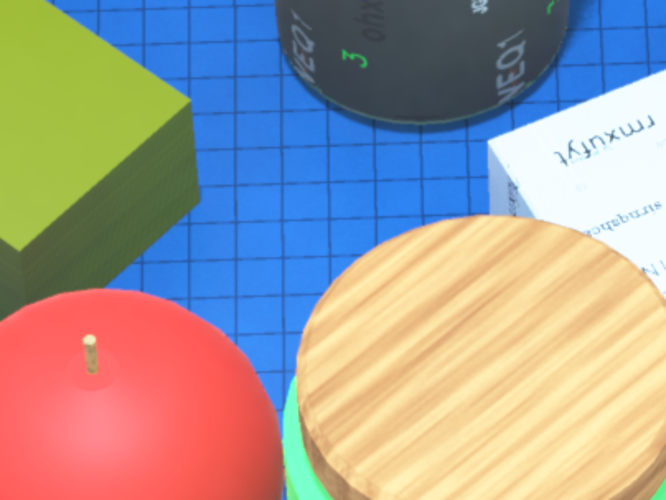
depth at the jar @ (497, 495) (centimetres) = 118.3
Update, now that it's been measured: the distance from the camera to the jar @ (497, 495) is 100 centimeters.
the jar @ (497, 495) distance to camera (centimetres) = 100
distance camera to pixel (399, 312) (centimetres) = 102.2
